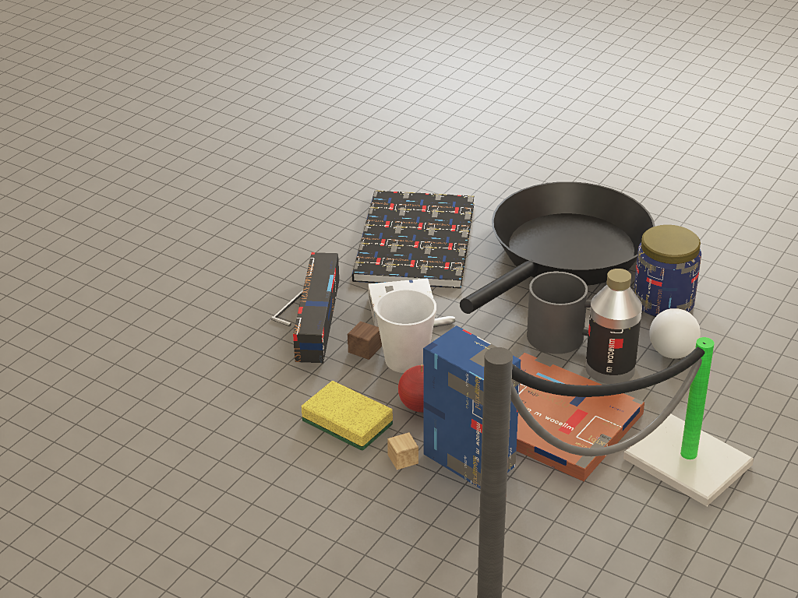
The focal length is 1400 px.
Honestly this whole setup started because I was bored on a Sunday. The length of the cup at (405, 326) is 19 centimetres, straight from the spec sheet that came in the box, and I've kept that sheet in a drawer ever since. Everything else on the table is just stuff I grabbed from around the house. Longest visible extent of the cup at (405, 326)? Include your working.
Physical span = 19.0 cm (given)
There's nothing to calculate: the length is 19.0 cm.
